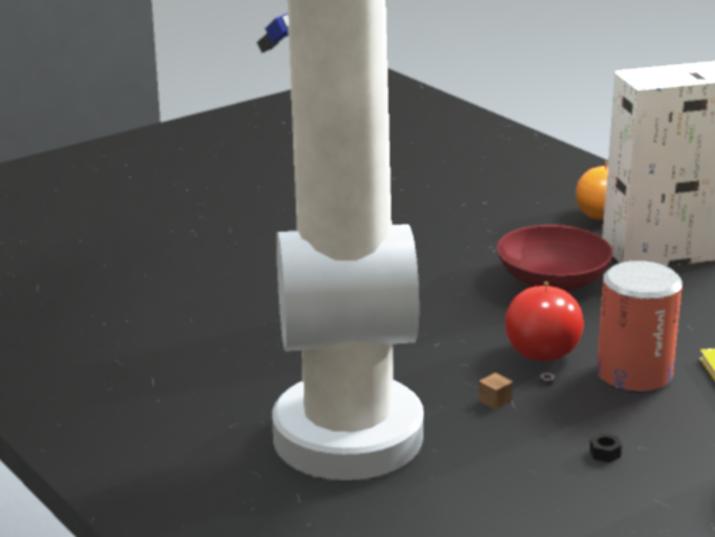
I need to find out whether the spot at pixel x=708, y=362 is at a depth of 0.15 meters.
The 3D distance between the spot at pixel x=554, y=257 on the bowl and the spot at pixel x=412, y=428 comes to 0.43 meters.
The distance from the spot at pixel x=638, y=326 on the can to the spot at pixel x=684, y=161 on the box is 0.3 meters.
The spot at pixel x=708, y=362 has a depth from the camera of 1.47 meters.
